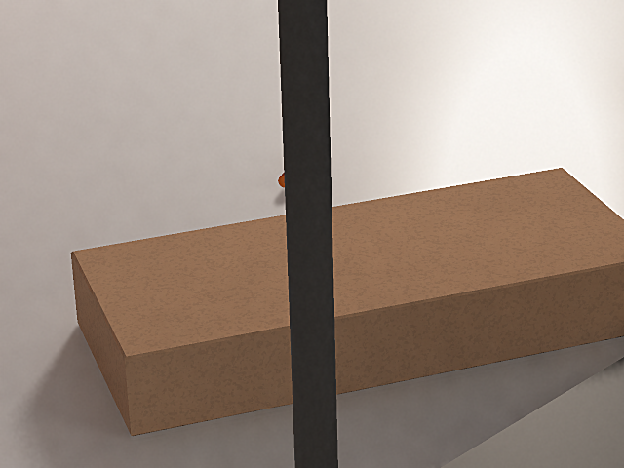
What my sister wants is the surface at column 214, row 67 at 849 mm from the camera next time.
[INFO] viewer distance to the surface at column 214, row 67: 944 mm
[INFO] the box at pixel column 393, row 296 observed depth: 640 mm
